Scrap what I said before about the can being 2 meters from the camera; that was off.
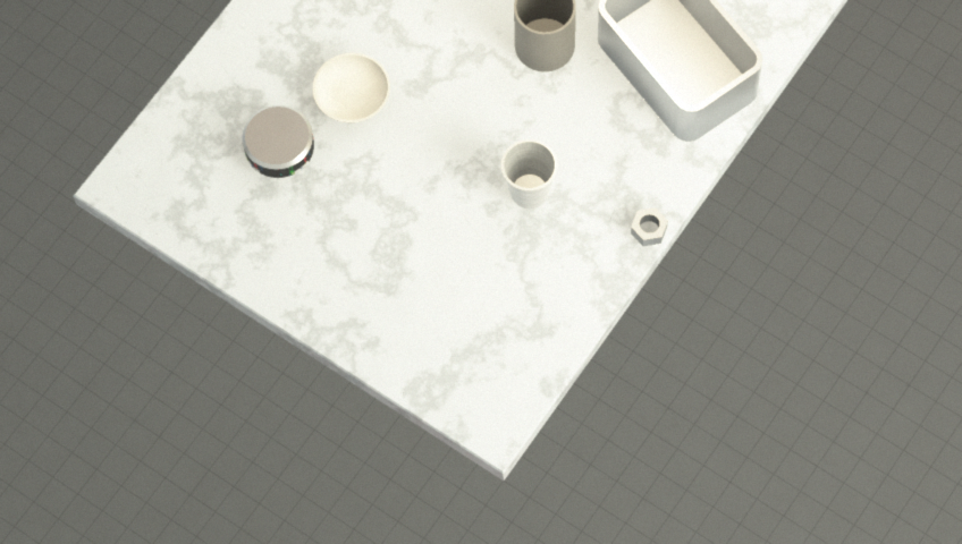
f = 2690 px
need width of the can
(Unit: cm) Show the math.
Distance from the camera ~ 323.3 cm
Edge pixels: (243, 141), (313, 141)
Apparent size = 313 - 243 = 70 px
True size = distance from the camera * apparent size / focal length = 323.3 * 70 / 2690 = 8.4 cm
